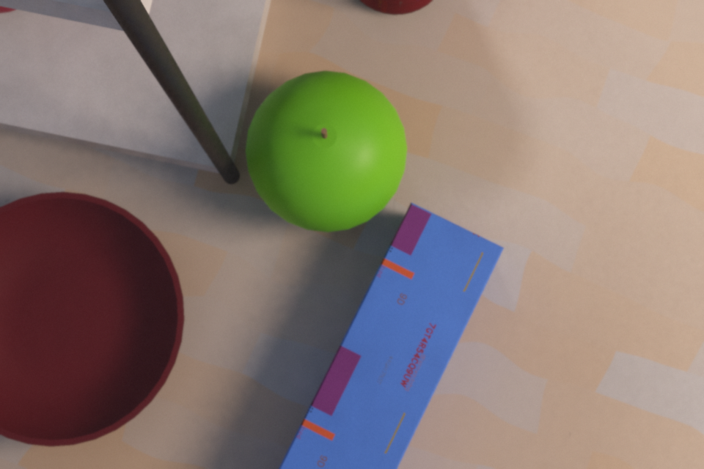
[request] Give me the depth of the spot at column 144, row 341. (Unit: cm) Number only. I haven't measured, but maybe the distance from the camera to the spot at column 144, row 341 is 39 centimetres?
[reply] 53.3
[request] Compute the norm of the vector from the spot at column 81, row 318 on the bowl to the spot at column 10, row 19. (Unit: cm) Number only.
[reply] 15
